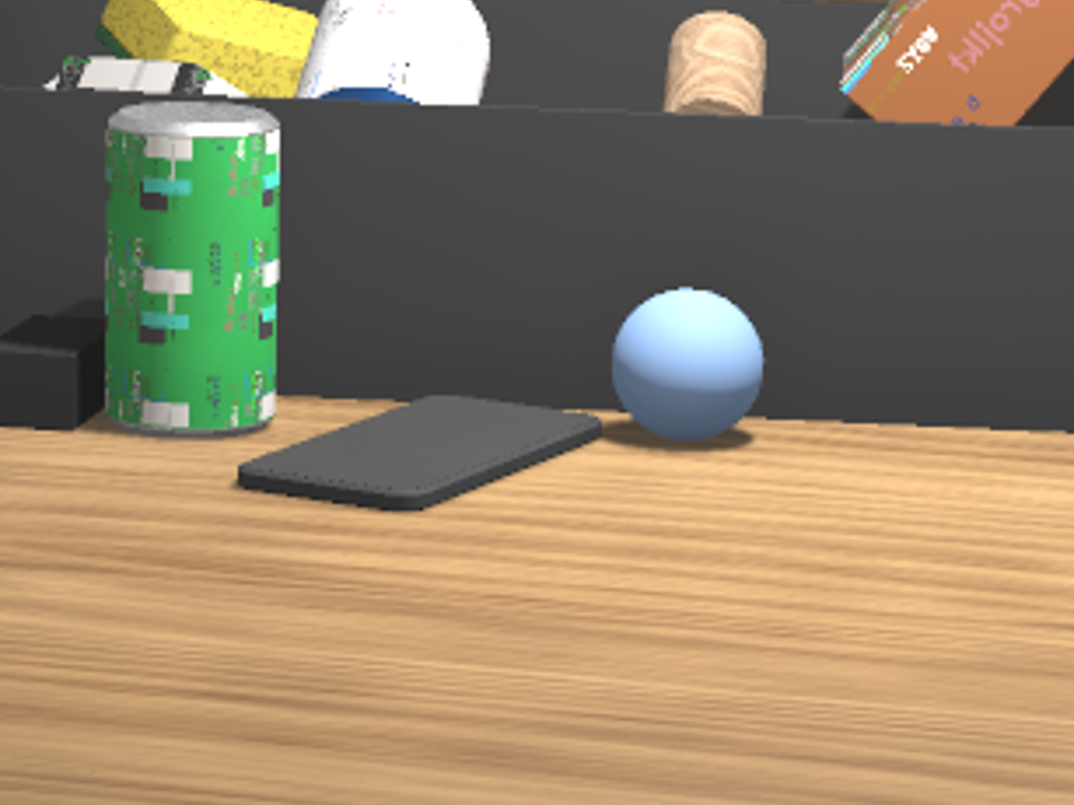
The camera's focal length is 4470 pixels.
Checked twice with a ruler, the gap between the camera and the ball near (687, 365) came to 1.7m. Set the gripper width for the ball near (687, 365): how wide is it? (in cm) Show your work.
Distance = 170.0 cm (given)
Edge pixels: (613, 365), (760, 365)
Span in pixels = 760 − 613 = 147 px
True span = distance × span in pixels / focal length = 170.0 × 147 / 4470 = 5.6 cm
